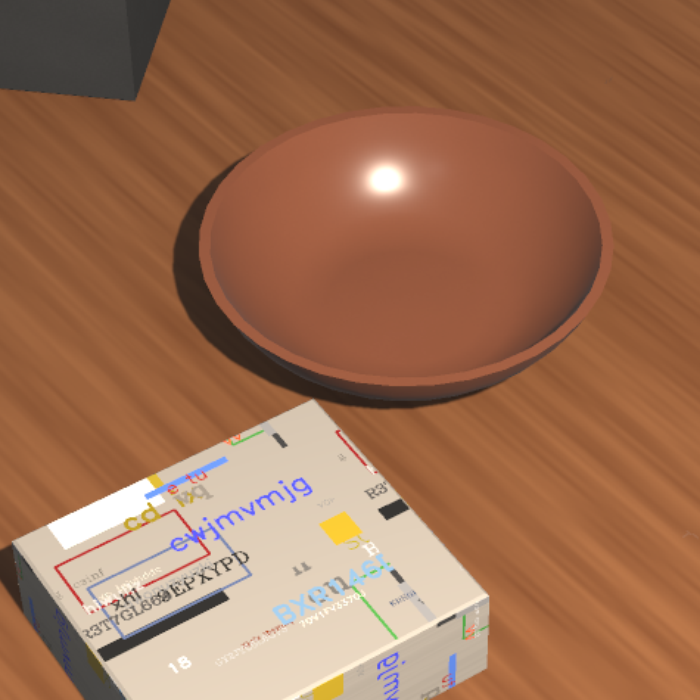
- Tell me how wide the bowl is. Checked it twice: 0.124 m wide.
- 0.124 m
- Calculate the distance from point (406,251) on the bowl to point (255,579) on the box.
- ~0.166 m
